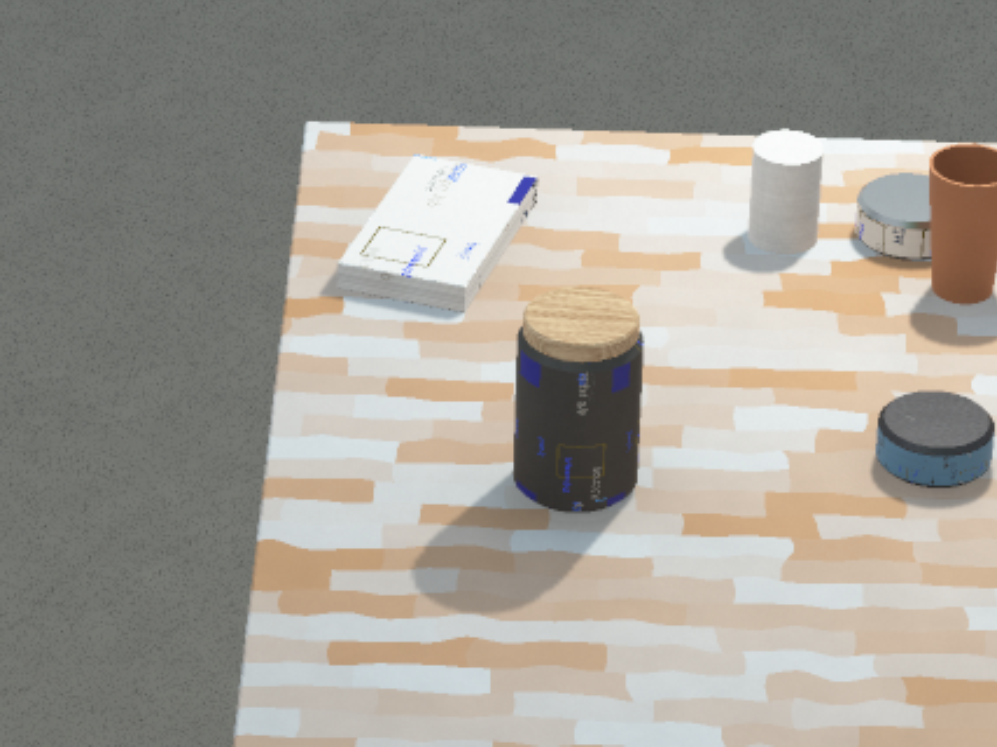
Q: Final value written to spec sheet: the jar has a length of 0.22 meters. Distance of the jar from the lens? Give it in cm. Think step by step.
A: Physical span = 22.0 cm (from the question)
Edge pixels: (575, 512), (582, 288)
Apparent span = √((582 − 575)² + (512 − 288)²) = 224 px
Focal length ≈ 4790 px
Distance = focal length × physical span ÷ apparent span = 4790 × 22.0 ÷ 224 = 470.4 cm
